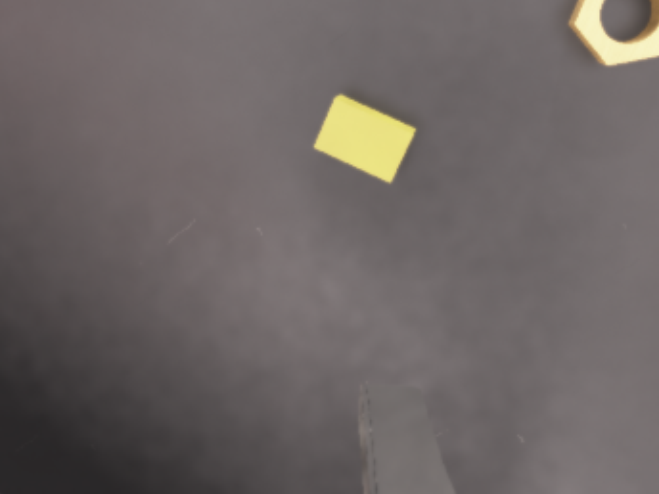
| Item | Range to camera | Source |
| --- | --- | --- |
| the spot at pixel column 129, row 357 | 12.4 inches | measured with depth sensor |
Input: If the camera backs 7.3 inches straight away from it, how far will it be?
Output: 19.7 inches
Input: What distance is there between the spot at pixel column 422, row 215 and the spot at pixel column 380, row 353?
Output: 2.3 inches
